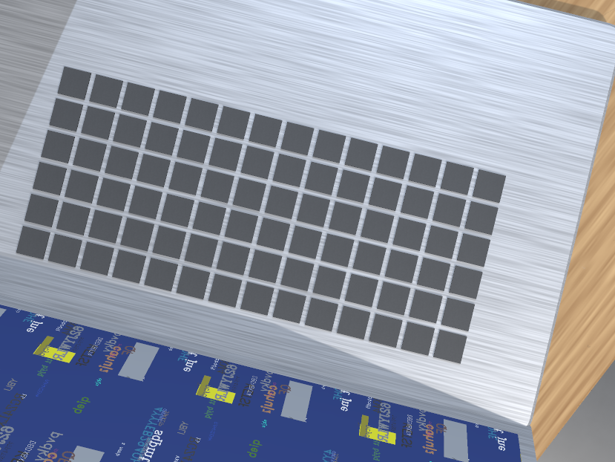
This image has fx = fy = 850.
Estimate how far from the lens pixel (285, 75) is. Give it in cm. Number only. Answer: 49.2
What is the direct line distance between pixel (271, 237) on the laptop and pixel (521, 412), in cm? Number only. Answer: 17.5
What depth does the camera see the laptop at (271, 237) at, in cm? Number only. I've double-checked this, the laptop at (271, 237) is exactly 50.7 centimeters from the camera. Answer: 50.7
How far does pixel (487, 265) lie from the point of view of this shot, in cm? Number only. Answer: 50.5
